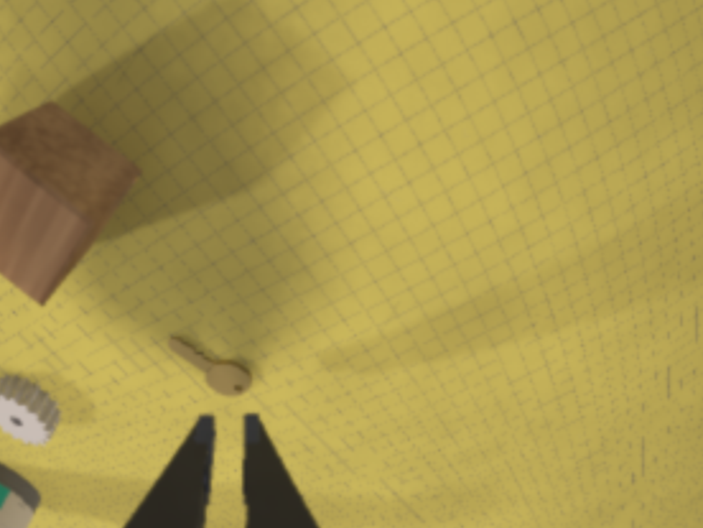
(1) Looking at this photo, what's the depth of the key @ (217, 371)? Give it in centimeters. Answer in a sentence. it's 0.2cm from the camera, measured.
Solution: I think there's been a mix-up: it looks like 17.4cm, not 0.2cm.
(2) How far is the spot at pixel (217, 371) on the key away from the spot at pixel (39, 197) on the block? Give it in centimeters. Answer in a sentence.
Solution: The distance is about 10.1cm.
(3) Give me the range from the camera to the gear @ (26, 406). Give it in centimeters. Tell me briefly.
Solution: Somewhere near 17.2cm.
